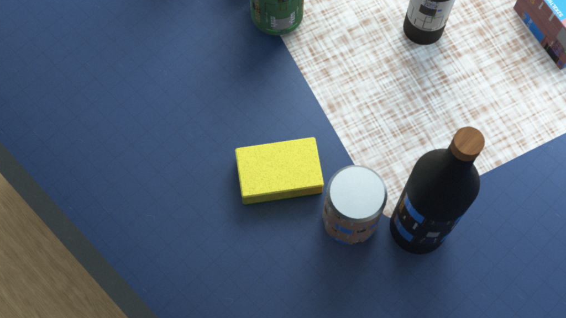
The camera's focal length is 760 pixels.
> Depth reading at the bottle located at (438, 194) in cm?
82 centimetres
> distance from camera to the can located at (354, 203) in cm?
92 centimetres
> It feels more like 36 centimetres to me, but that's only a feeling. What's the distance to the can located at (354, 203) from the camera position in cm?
92 centimetres
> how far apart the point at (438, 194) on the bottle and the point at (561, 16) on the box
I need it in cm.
40 centimetres
